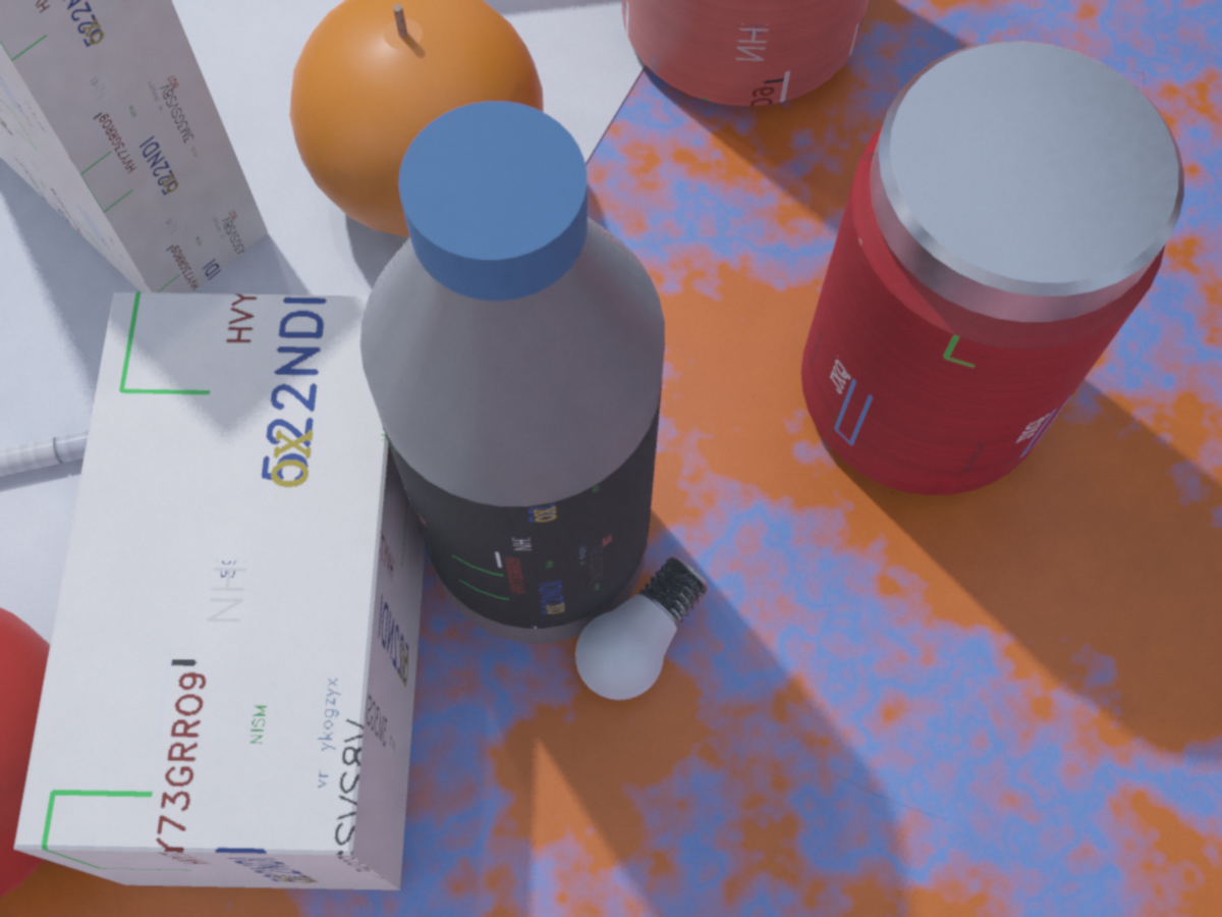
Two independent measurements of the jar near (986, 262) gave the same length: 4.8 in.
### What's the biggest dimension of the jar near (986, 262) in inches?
4.8 in.

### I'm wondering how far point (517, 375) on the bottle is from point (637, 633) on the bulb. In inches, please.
~4.8 in.

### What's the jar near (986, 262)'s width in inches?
~2.6 in.

